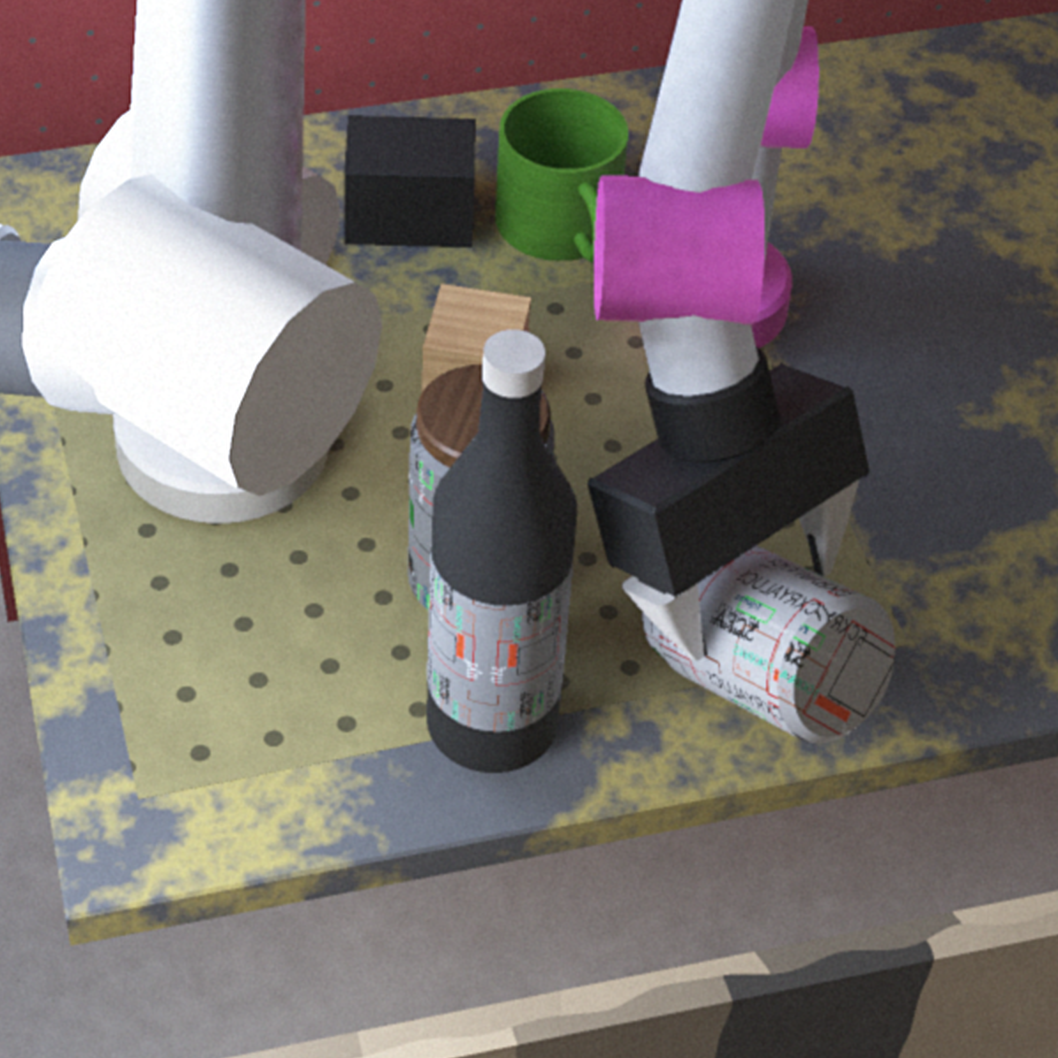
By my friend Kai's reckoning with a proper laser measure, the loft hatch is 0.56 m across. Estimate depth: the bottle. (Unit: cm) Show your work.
Physical size ≈ 7.3 cm
Opposite edges: (432, 548), (572, 553)
Apparent size = √((572 − 432)² + (553 − 548)²) = 140 px
Focal length ≈ 2550 px
Distance = focal length × physical size ÷ apparent size = 2550 × 7.3 ÷ 140 = 133.0 cm
